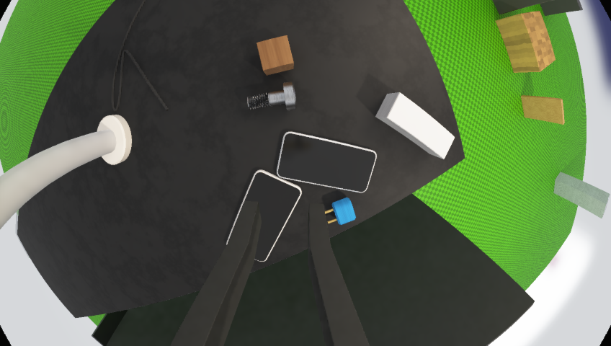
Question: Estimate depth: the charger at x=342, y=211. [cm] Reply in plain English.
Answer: Approximately 31.3 cm.

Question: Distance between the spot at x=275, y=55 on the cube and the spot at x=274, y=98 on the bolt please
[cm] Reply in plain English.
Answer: The distance is about 5.6 cm.

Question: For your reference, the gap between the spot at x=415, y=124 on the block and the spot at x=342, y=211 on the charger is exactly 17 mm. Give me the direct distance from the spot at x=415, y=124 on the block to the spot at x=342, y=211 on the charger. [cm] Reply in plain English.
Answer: About 16.6 cm, going by the photo. Is 17 mm a typo?

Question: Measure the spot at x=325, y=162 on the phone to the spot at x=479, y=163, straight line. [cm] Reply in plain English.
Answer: The distance is about 143.9 cm.

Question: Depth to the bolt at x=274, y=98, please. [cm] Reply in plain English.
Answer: 25.7 cm.

